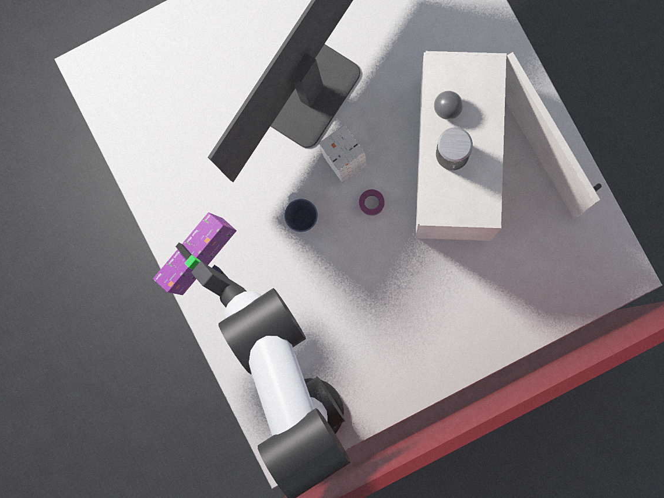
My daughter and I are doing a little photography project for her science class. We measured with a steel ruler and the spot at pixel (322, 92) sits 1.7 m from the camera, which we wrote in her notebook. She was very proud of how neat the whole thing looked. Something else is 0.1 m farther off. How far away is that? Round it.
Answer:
1.8 m.
